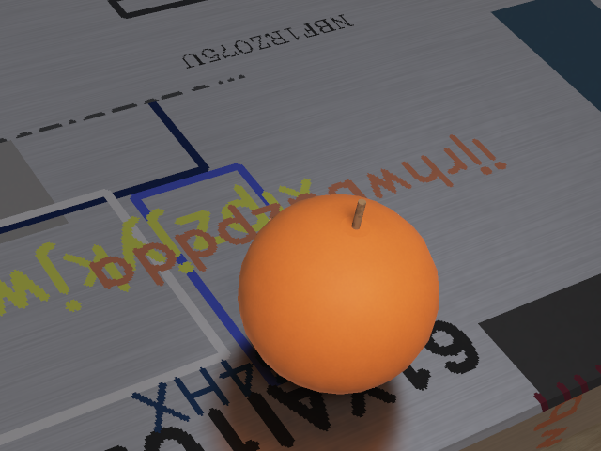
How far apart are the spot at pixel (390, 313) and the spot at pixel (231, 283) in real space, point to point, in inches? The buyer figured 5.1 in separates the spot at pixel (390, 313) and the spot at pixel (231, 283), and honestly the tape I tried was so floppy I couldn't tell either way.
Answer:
3.2 in.
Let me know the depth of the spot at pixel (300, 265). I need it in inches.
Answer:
16 in.
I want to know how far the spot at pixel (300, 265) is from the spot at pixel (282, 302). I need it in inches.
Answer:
0.5 in.
